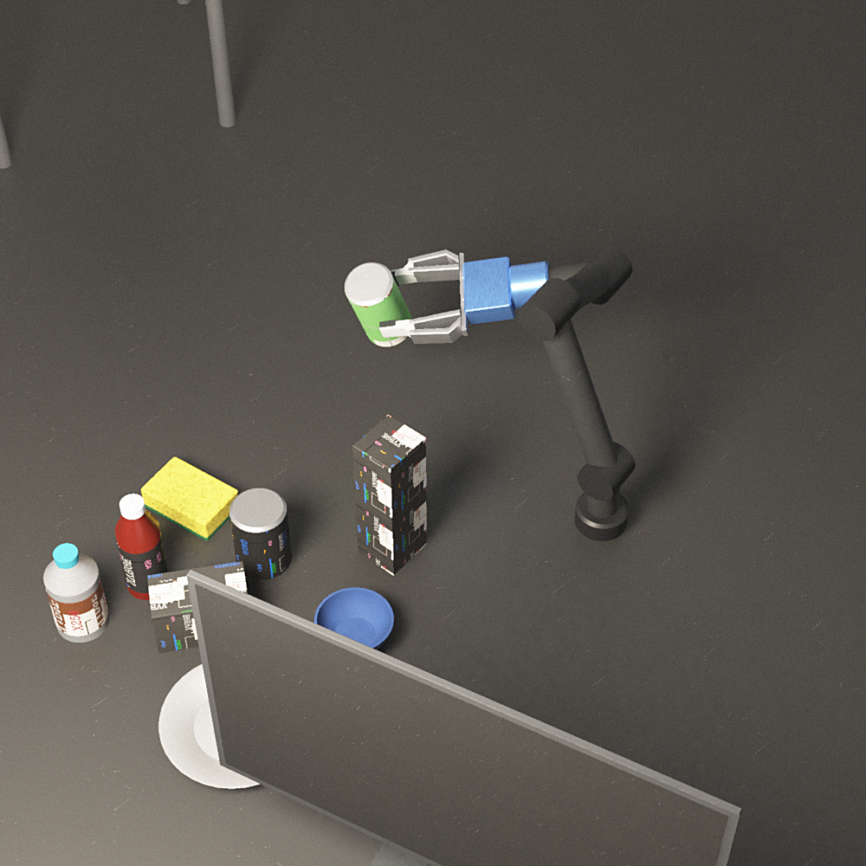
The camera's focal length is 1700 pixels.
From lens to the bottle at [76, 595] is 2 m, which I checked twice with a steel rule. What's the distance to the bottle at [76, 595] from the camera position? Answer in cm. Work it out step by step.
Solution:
Distance from the camera = 200.0 cm (your figure)
Answer: 200.0 cm
